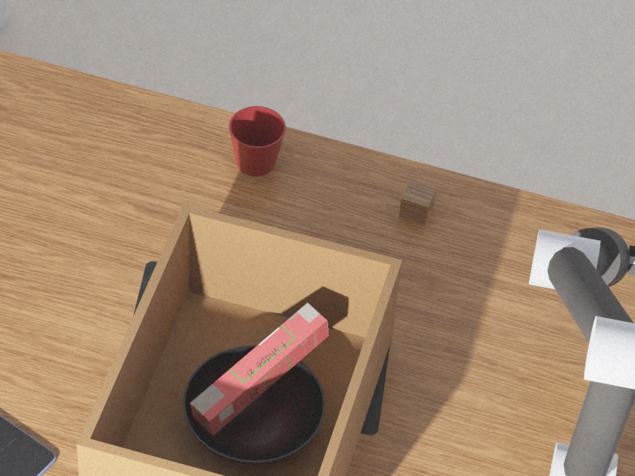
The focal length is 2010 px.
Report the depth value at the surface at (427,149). Around 13.2 feet.
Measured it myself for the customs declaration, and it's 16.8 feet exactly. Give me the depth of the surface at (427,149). 16.8 feet.
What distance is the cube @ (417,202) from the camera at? Around 11.9 feet.
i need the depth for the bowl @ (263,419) Around 11 feet.
